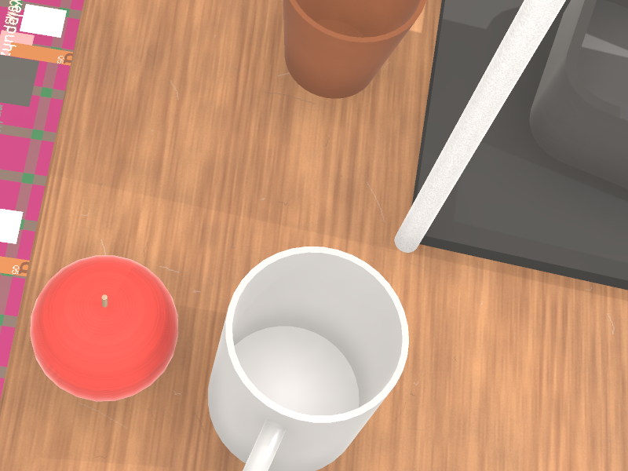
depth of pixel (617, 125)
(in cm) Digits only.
62.8
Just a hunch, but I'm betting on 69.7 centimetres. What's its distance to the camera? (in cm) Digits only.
62.8
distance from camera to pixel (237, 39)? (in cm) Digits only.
68.9
